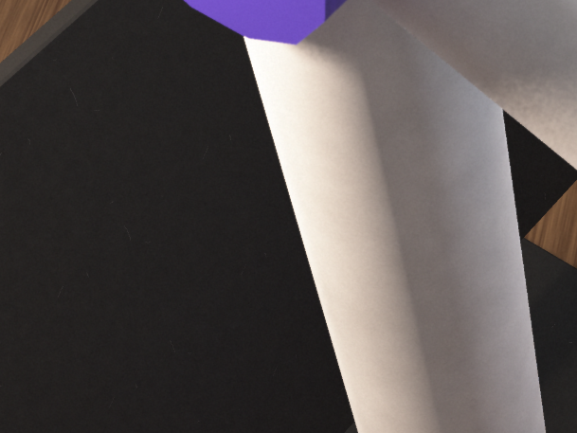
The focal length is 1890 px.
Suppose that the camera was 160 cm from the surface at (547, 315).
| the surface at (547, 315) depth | 160 cm |
